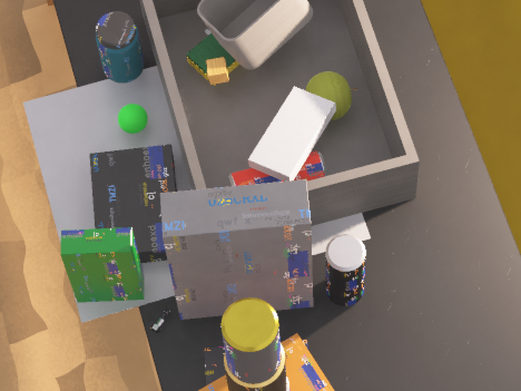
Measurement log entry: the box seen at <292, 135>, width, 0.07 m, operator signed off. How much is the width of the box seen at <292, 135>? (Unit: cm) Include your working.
Physical size ~ 7.0 cm (as stated)
So the width is 7.0 cm.
